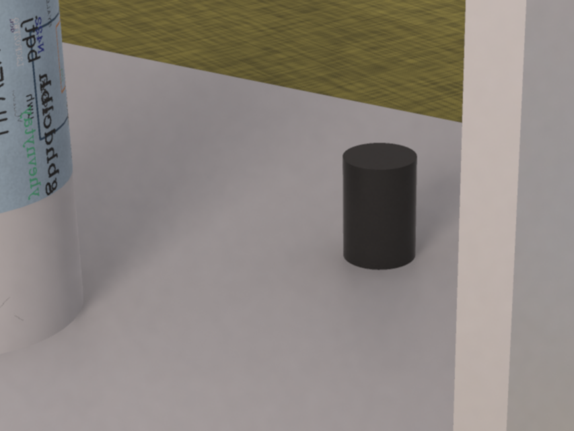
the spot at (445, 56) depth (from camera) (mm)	645
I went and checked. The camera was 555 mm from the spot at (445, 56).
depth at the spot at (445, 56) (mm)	555
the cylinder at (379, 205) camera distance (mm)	361
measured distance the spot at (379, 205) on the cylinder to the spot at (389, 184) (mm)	6
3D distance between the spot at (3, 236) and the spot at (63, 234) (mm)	18
